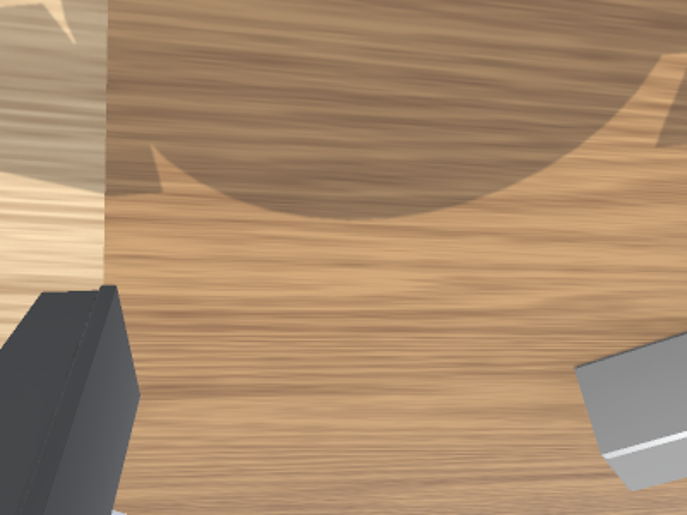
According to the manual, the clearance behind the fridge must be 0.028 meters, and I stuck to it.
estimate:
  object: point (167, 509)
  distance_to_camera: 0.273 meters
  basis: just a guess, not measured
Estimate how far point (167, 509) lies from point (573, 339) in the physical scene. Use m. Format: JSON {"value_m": 0.134}
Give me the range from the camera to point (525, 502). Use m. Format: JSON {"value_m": 0.294}
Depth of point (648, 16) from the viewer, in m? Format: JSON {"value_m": 0.117}
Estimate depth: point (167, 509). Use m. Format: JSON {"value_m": 0.258}
